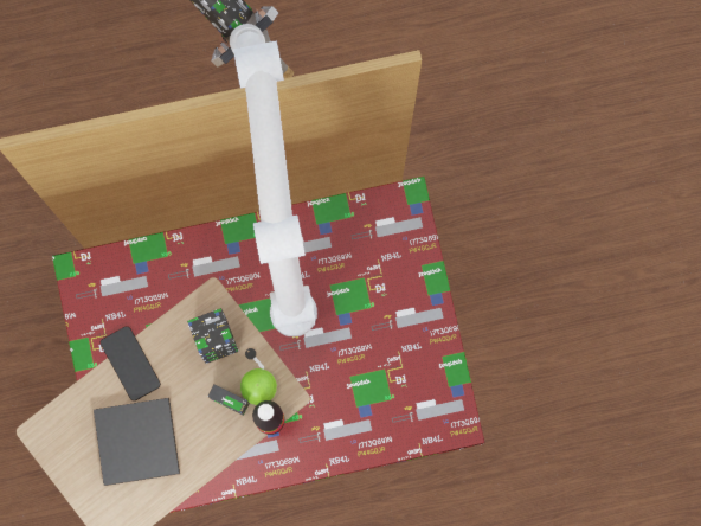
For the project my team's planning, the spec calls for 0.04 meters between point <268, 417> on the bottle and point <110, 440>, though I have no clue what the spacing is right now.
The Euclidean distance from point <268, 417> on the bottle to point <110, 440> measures 0.38 meters.
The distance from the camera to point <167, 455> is 3.86 meters.
